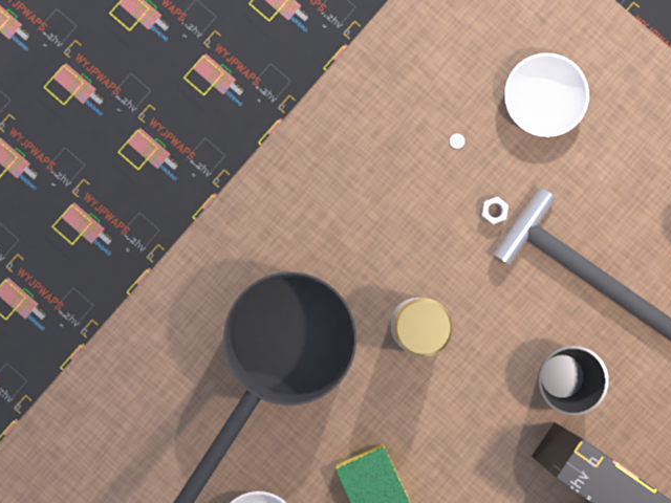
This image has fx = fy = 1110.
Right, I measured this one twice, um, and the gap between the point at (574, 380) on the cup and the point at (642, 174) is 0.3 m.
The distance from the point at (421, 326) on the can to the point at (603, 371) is 0.25 m.
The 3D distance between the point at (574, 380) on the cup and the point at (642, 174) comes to 0.3 m.
